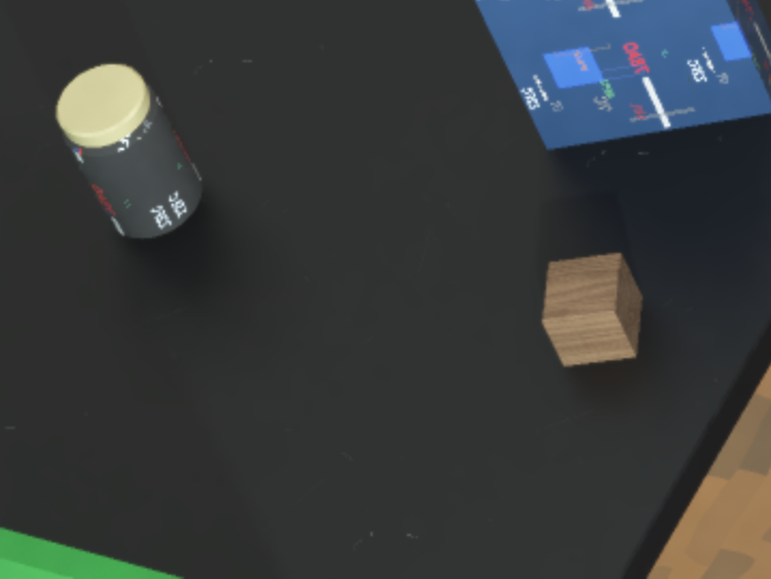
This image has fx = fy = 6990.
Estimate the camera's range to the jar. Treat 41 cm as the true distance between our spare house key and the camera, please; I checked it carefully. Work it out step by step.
Real size ≈ 6.9 cm
Edge pixels: (83, 175), (172, 127)
Apparent size = sqrt((172 - 83)^2 + (175 - 127)^2) = 101 px
Depth = focal length * real size / apparent size = 6990 * 6.9 / 101 = 477.5 cm
